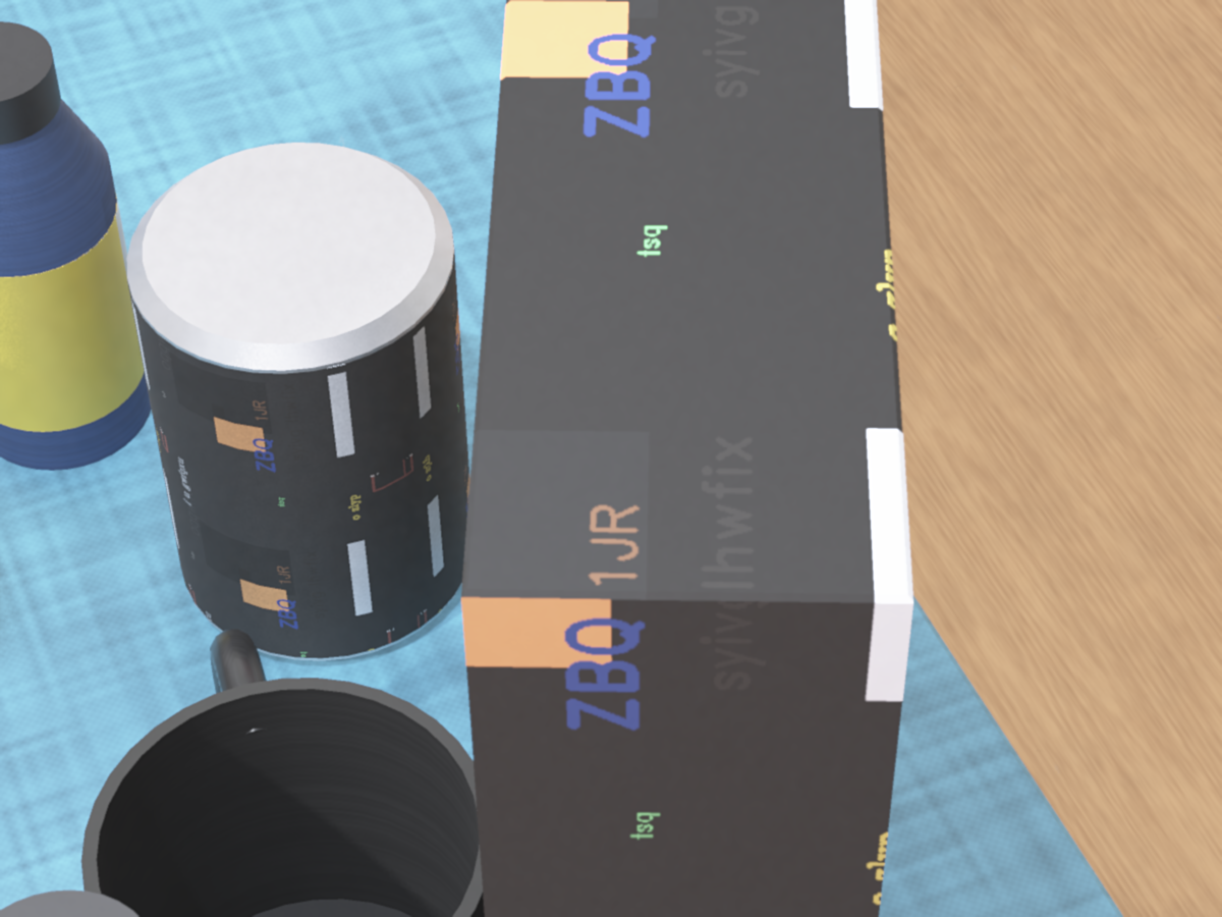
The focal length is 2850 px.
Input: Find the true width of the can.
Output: 7.2cm
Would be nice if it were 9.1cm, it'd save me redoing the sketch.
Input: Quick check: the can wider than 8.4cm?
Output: Nope
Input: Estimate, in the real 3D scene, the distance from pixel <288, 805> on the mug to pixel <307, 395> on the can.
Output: Somewhere around 9cm.
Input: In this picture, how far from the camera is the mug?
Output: Estimated at 62.2cm.
